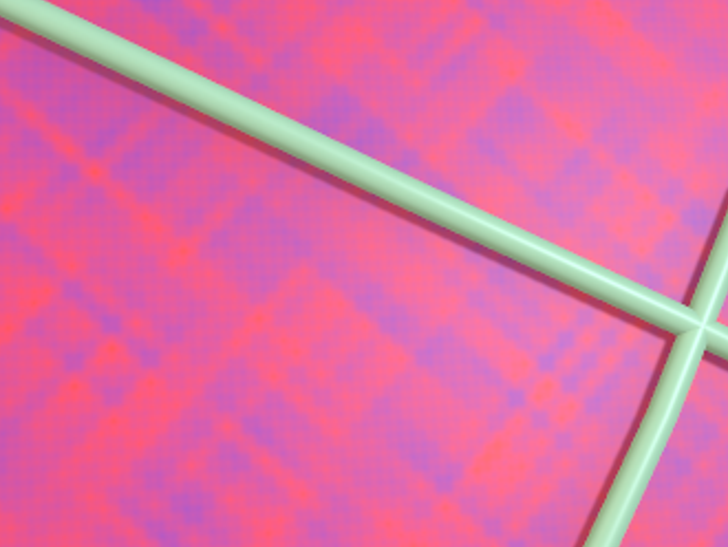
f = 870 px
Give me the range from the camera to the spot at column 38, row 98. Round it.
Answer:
about 15cm
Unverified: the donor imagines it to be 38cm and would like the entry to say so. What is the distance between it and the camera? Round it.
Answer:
about 15cm
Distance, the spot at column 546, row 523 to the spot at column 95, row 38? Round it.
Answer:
about 11cm
